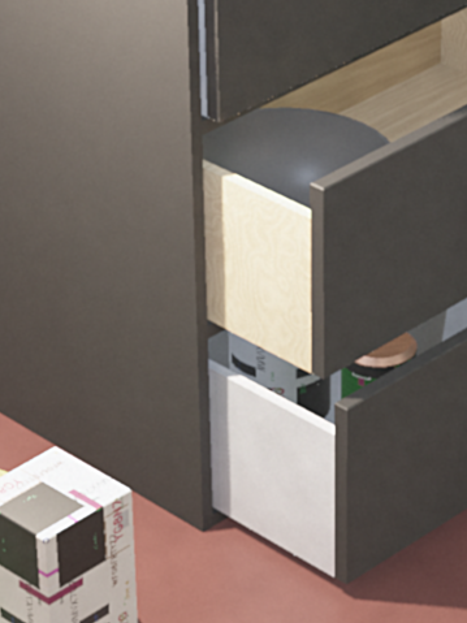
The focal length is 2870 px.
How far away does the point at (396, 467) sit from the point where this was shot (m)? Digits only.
1.99
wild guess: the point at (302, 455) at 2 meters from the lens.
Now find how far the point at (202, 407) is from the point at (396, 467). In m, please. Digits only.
0.14
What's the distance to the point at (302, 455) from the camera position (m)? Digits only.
1.98
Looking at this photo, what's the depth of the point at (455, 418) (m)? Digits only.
2.02
